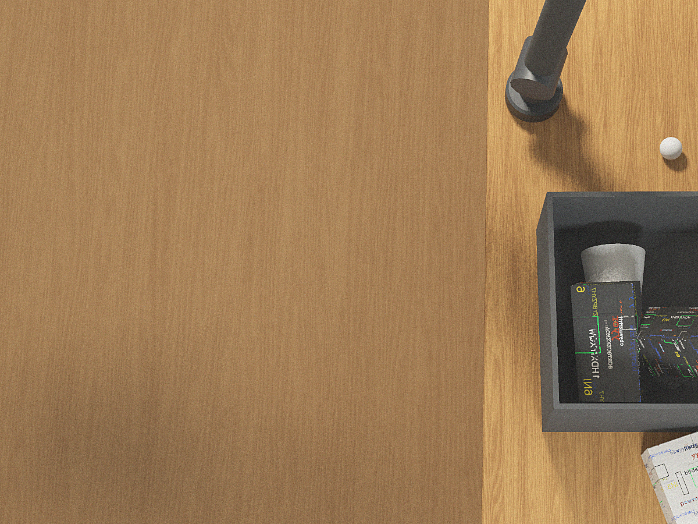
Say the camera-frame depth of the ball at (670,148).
2.24 m
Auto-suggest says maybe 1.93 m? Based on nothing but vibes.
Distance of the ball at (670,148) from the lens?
2.24 m
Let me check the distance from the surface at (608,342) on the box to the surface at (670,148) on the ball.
0.33 m
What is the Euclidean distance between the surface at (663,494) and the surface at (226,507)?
1.11 m
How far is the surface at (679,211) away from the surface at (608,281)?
0.14 m
